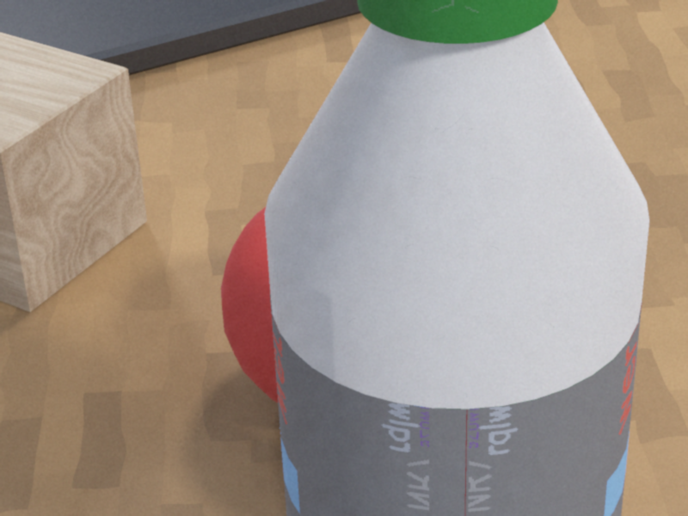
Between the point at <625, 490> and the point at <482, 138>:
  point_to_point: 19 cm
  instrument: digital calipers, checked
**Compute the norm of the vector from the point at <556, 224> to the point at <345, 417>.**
It comes to 5.5 cm.

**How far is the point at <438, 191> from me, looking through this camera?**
The depth is 26.1 cm.

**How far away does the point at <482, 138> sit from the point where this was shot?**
26 cm from the camera.

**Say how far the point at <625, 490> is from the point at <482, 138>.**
I get 19 cm.

